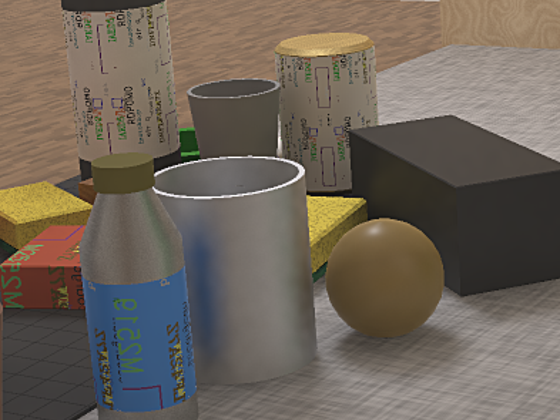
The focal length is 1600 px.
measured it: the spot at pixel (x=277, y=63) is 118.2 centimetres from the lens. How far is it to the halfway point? 59.1 centimetres
